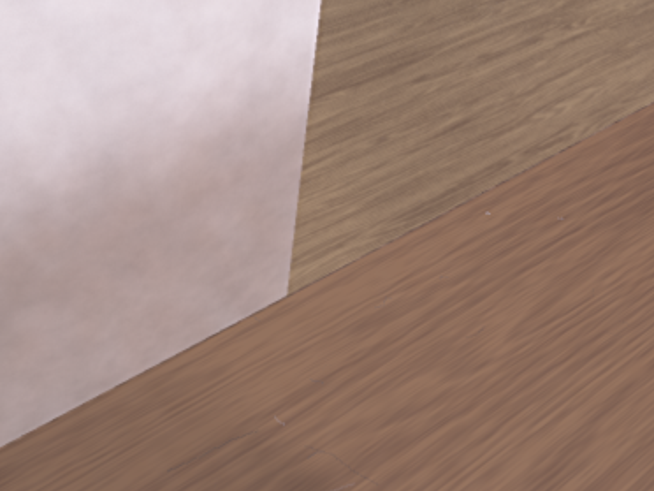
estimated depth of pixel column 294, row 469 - 0.185 metres
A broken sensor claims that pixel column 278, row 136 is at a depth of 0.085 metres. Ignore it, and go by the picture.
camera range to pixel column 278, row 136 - 0.667 metres
